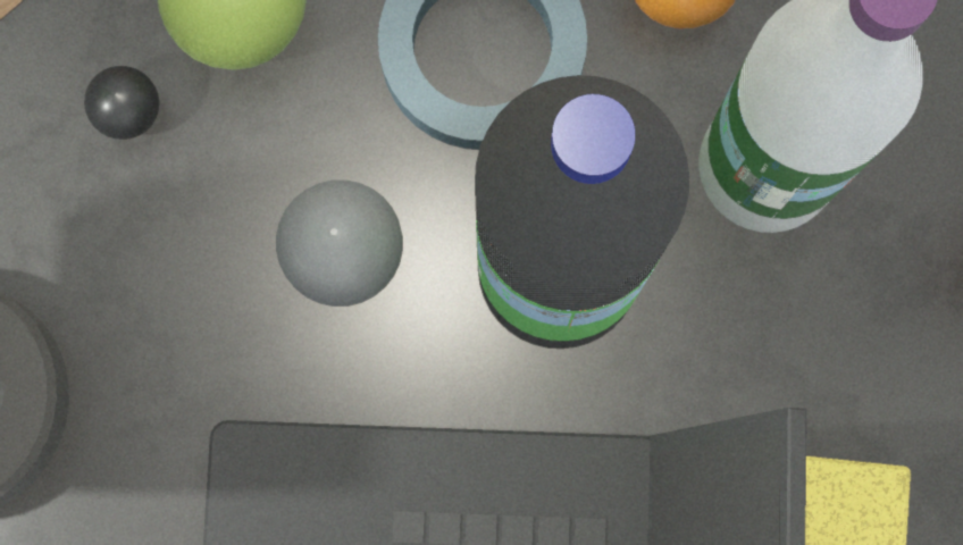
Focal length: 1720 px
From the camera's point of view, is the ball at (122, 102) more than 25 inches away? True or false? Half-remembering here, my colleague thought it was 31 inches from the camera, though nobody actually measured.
True.

